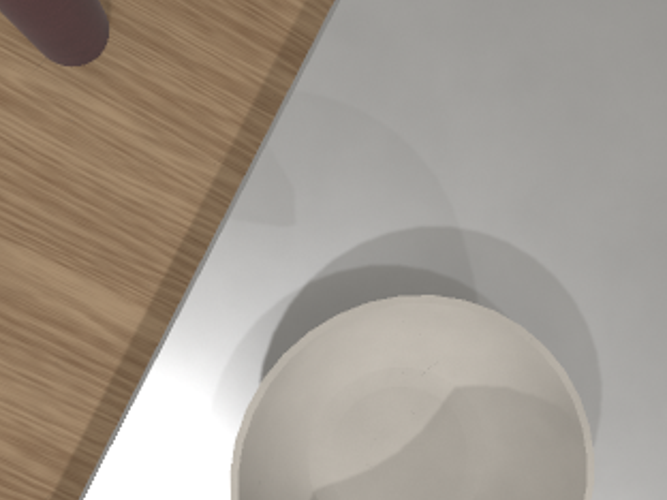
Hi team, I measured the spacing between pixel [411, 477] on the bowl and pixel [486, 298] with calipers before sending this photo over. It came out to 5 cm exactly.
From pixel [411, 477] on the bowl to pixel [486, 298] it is 5 cm.
